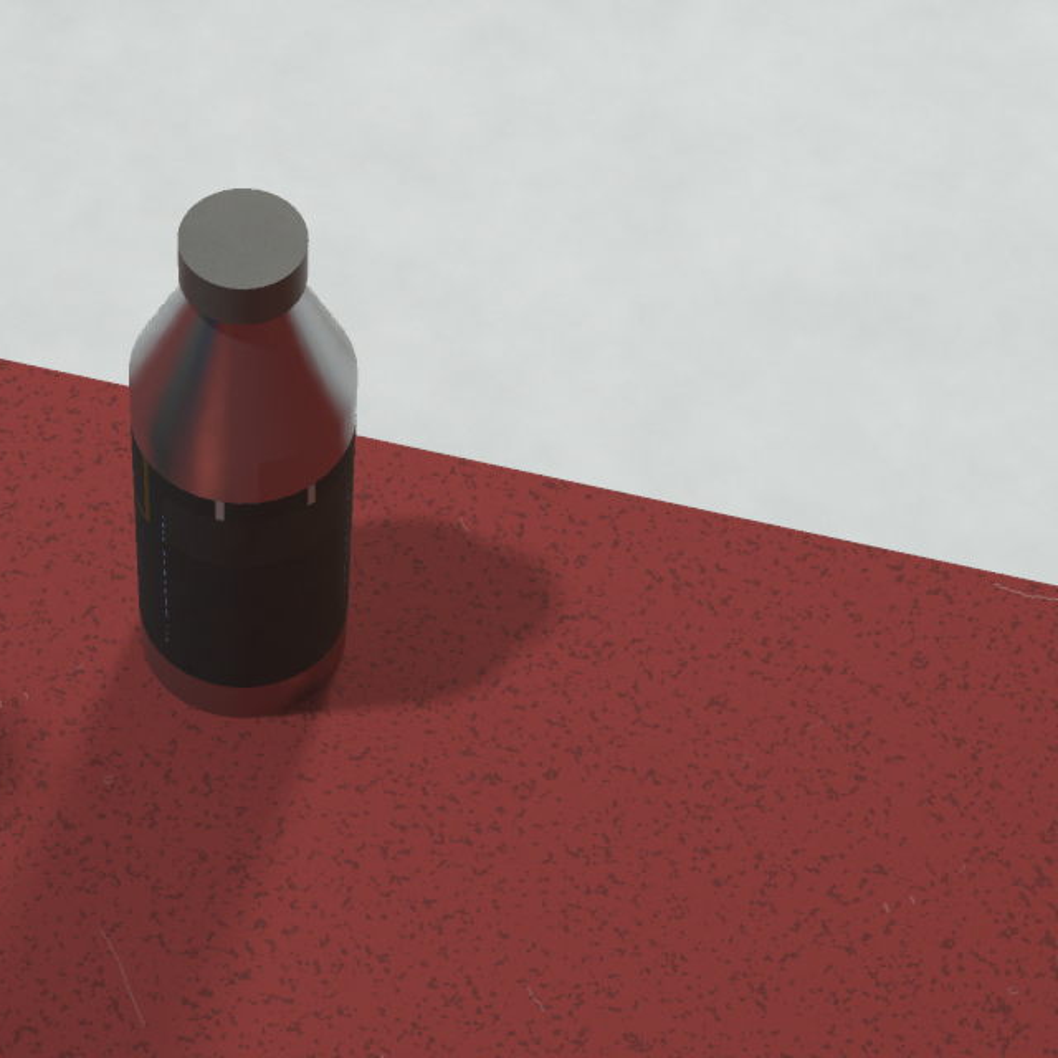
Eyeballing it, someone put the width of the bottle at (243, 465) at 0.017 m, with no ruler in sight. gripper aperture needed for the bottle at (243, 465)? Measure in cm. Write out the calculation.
Depth ≈ 81.9 cm
Opposite edges: (133, 452), (354, 452)
Apparent size = 354 − 133 = 221 px
Focal length ≈ 3390 px
True size = depth × apparent size / focal length = 81.9 × 221 / 3390 = 5.3 cm
